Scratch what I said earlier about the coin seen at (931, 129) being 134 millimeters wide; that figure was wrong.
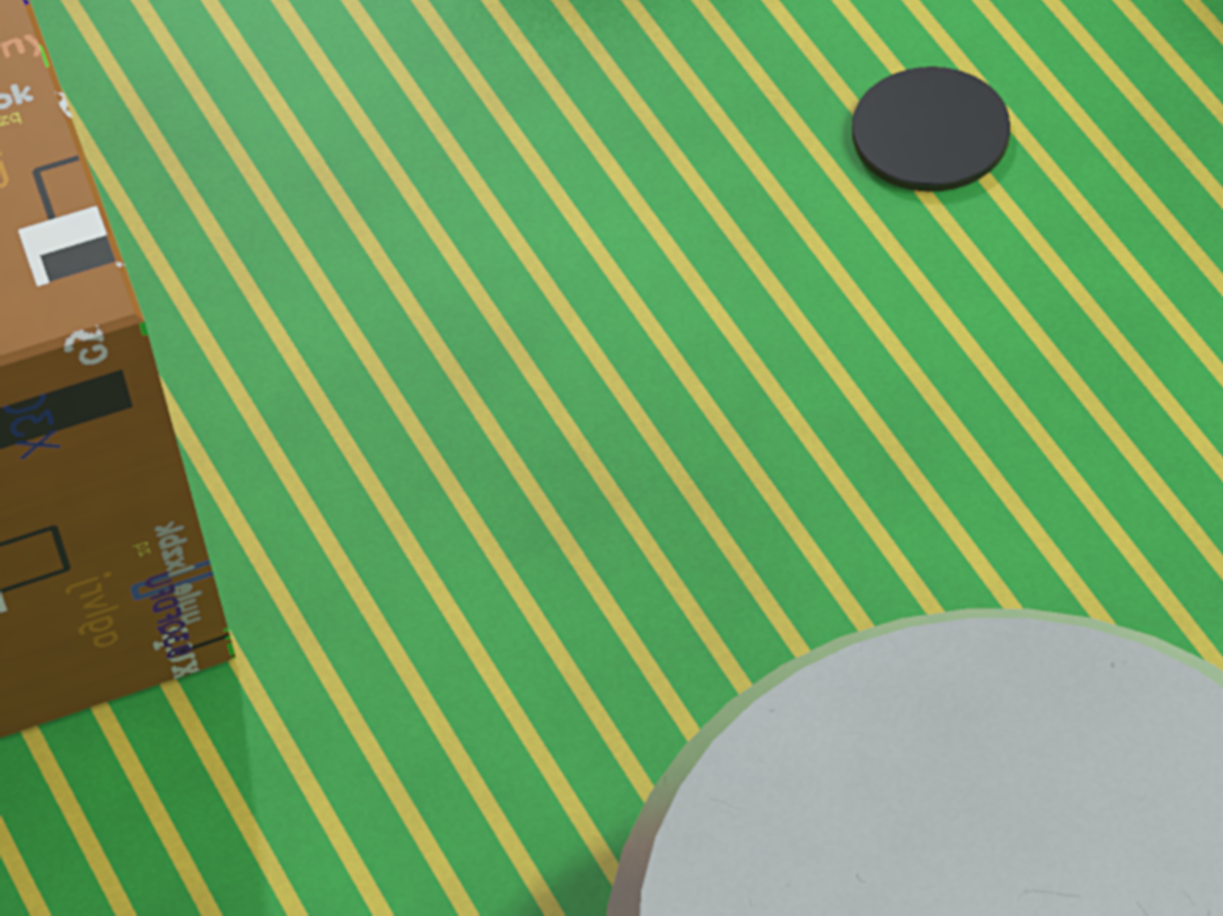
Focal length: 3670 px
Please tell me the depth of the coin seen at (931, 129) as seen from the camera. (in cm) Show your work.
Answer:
Physical span ~ 2.2 cm
Endpoints: (852, 128), (1009, 128)
Span in the image = 1009 - 852 = 157 px
Depth = focal length * physical span / span in the image = 3670 * 2.2 / 157 = 51.4 cm
